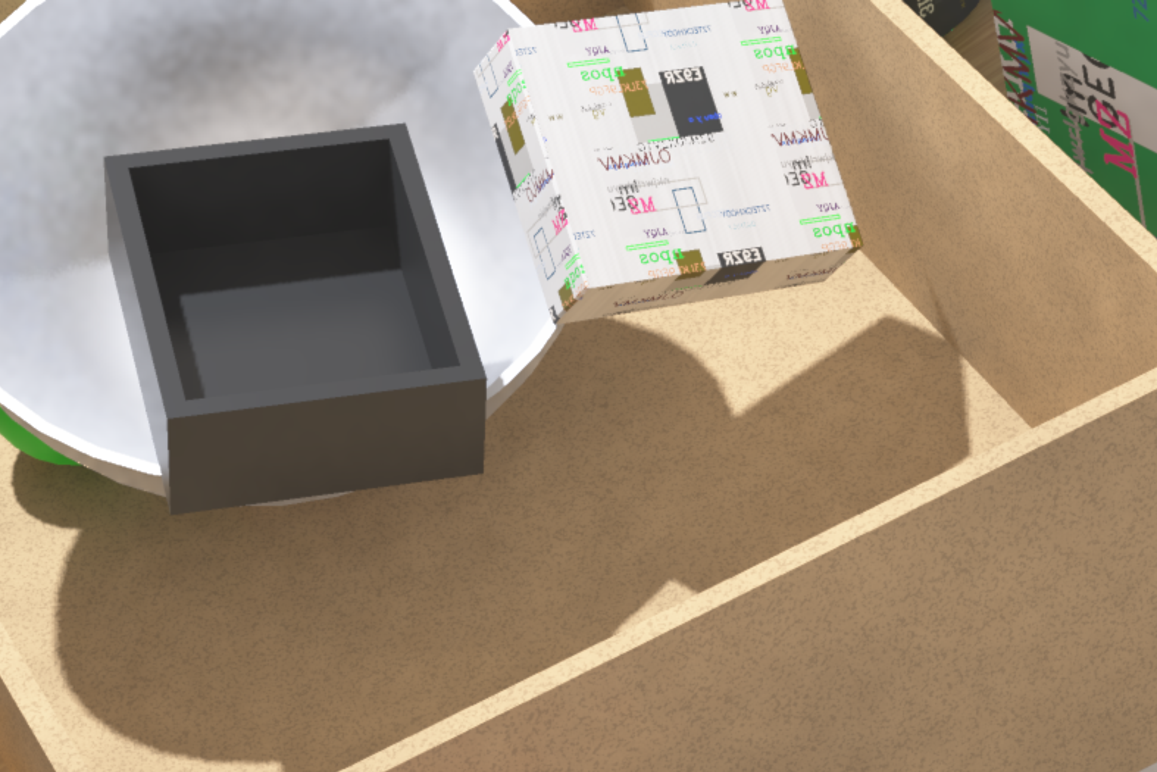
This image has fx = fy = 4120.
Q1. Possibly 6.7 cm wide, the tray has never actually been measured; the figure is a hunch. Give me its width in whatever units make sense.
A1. About 8.7 cm.

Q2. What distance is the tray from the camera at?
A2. About 111.8 cm.

